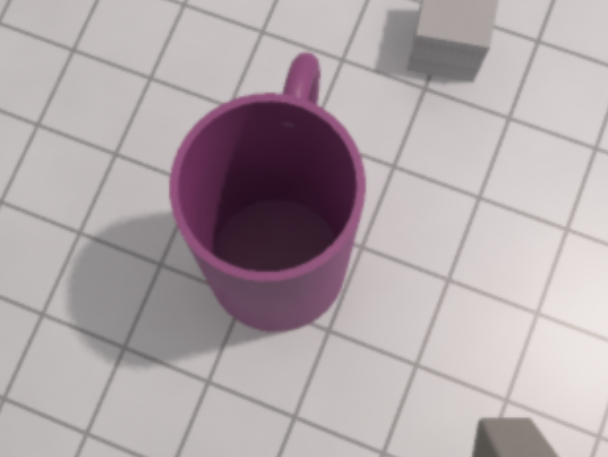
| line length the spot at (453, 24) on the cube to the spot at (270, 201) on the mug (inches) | 4.5 |
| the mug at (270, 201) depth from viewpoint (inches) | 14.7 |
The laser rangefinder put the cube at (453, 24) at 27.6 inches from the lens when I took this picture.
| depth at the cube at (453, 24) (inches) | 27.6 |
